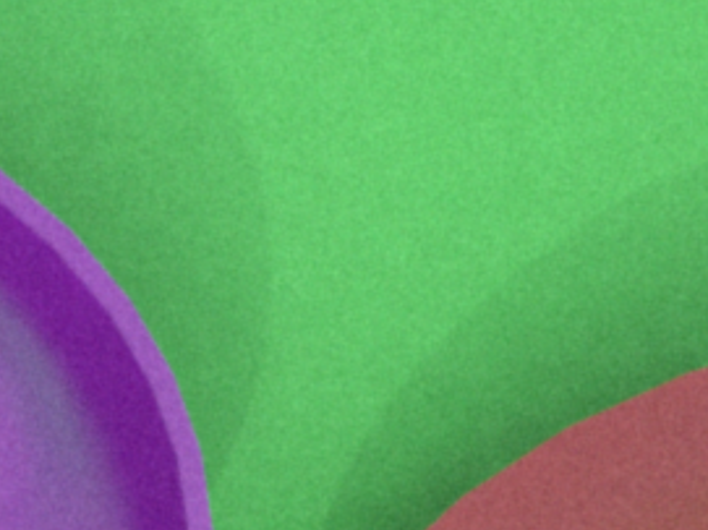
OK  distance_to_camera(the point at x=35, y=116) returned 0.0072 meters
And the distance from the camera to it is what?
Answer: About 0.235 meters, going by the photo. Is 0.0072 meters a typo?
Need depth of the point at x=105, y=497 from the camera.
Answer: Its depth is about 0.245 meters.
